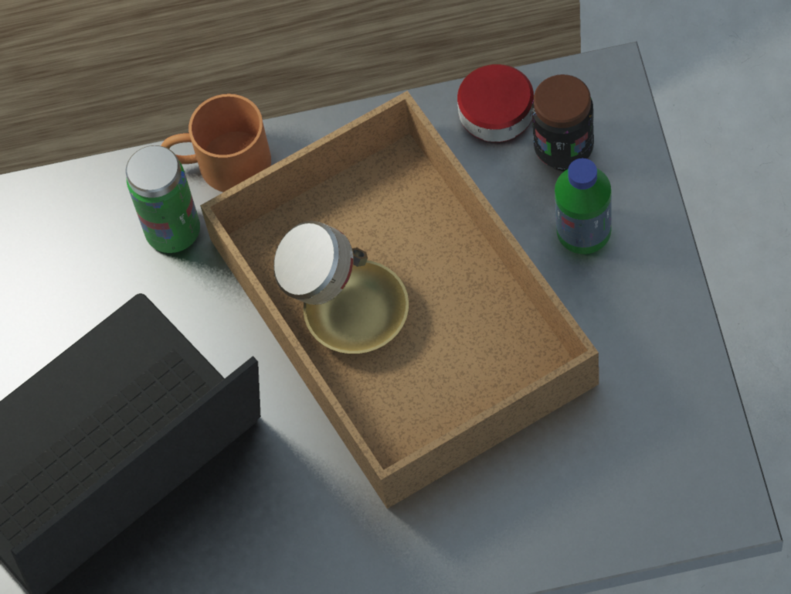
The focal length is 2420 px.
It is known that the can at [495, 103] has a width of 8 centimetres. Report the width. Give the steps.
Physical size = 8.0 cm, as given
So the width is 8.0 cm.
